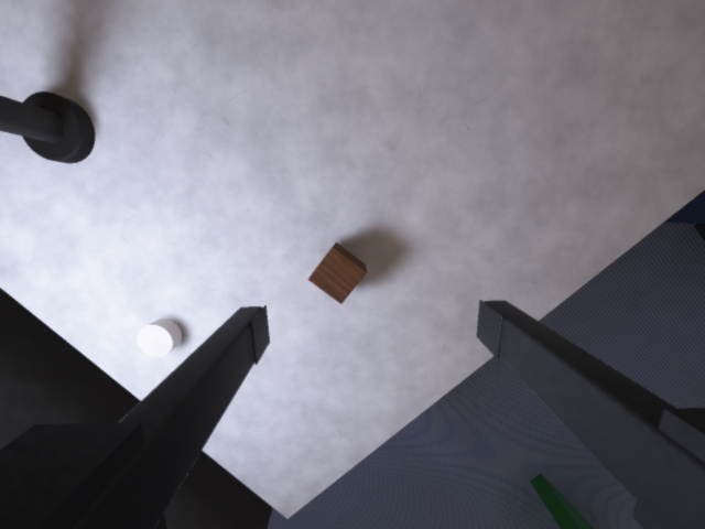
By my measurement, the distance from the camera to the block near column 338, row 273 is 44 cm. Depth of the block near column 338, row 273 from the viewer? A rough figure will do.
44 cm.
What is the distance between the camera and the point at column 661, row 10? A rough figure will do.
~43 cm.
